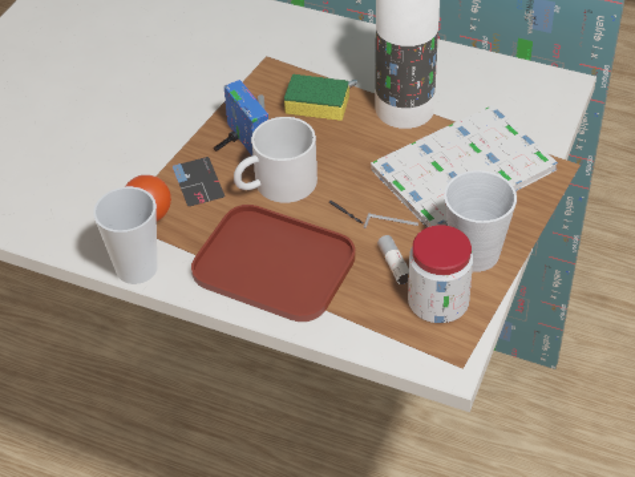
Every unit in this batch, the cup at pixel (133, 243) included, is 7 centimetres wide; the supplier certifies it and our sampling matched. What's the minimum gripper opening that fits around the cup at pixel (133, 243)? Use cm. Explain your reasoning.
Physical span ≈ 7.0 cm (given)
There's nothing to calculate: the width is 7.0 cm.
